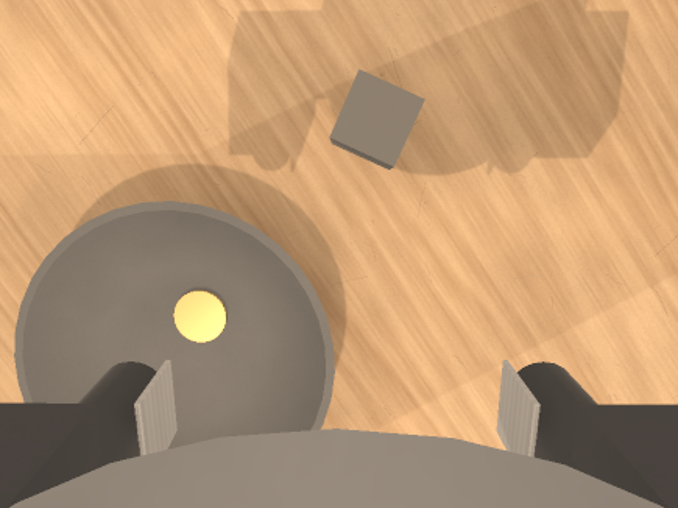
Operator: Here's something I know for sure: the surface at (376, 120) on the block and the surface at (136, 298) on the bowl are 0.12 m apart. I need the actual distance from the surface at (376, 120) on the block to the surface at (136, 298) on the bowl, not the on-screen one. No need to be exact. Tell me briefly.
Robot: 0.12 m, as you mentioned.
